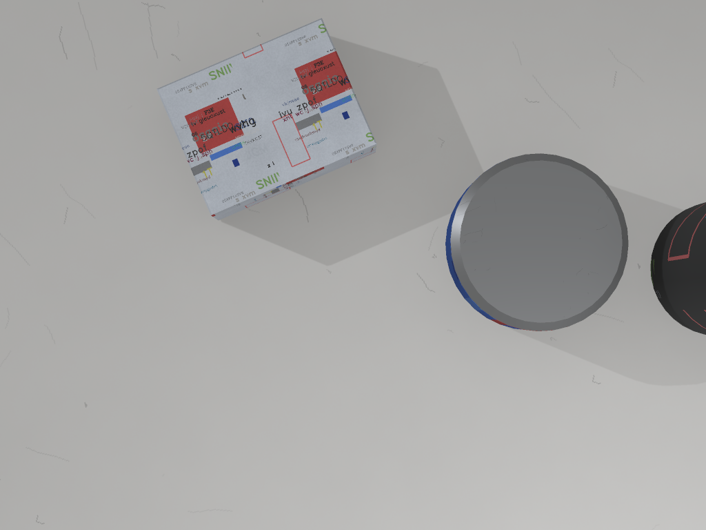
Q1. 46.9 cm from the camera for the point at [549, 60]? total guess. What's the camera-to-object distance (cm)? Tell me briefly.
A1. I'd estimate 52.4 cm.

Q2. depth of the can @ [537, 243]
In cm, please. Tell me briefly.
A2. Somewhere near 48.5 cm.

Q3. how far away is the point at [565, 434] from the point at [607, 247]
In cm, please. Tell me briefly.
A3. It comes to 9.9 cm.

